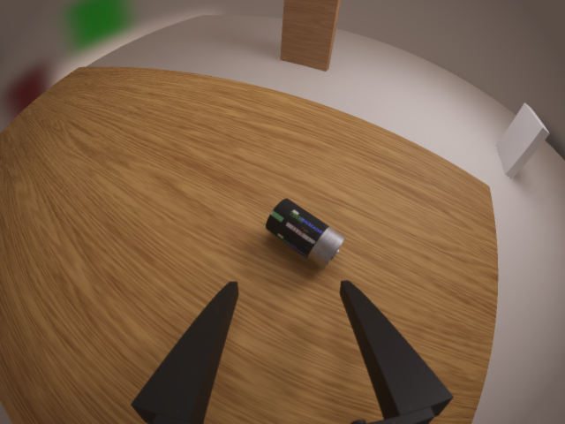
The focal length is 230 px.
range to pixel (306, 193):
242 millimeters
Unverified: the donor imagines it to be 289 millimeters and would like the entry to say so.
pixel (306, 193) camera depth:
242 millimeters
